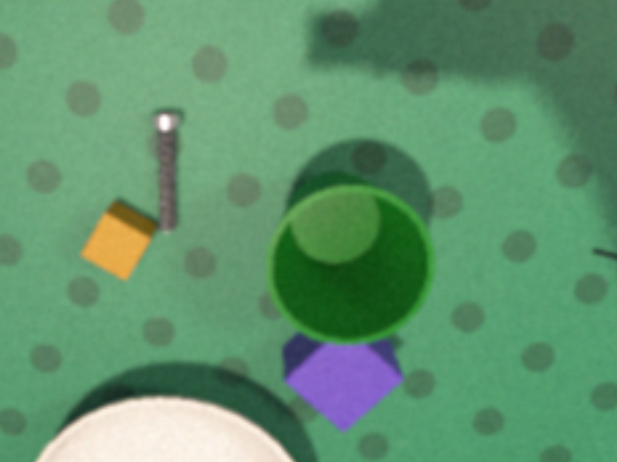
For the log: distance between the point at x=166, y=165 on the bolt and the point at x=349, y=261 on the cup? Somewhere around 0.111 m.
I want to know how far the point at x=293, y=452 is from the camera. The depth is 0.48 m.
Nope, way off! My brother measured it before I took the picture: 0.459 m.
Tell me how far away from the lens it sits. From what you told me, 0.459 m.
